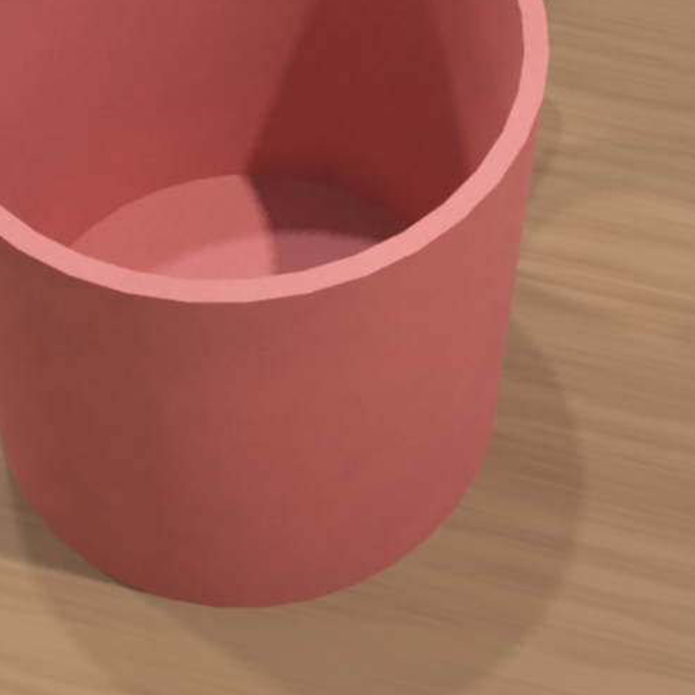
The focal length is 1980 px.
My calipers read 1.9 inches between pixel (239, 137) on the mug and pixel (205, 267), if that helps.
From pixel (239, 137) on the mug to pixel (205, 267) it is 1.9 inches.
